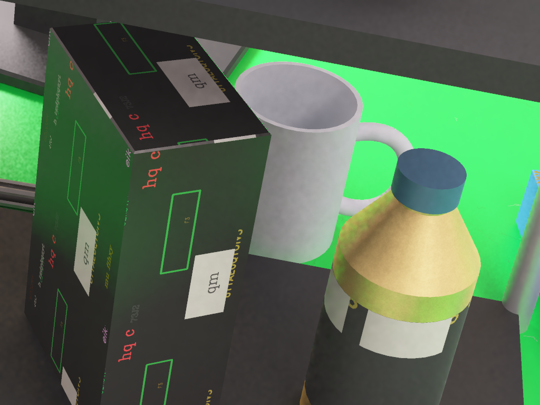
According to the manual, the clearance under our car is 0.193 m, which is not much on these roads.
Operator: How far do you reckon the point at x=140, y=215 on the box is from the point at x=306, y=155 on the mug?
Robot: 0.199 m.
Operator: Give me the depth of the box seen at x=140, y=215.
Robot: 0.621 m.
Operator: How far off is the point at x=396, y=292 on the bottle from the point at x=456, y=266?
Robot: 0.029 m.
